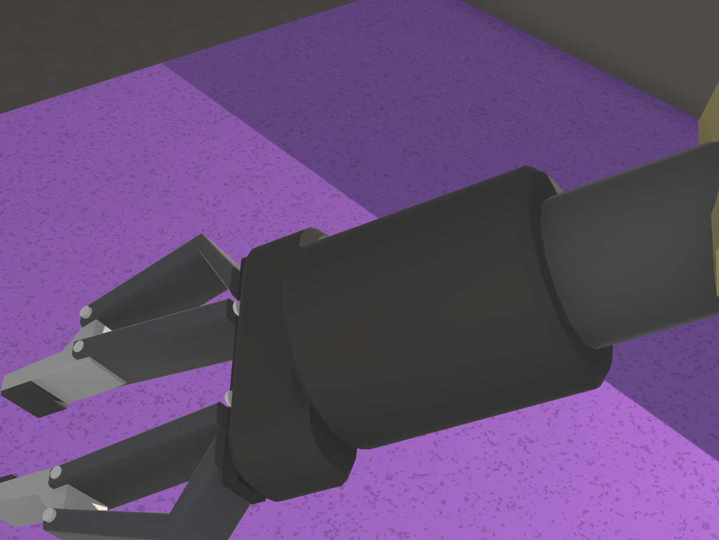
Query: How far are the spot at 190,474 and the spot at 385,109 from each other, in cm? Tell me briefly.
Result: 93.3cm
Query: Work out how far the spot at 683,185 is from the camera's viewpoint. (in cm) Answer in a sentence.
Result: Its depth is about 30.3cm.
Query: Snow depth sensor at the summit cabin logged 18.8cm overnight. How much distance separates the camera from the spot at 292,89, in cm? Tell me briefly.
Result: Estimated at 131.3cm.
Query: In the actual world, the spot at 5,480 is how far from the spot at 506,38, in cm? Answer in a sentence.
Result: It comes to 112.8cm.
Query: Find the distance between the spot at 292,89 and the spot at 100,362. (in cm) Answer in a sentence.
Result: It's about 92.6cm.
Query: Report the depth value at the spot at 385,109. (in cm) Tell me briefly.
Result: About 128.2cm.
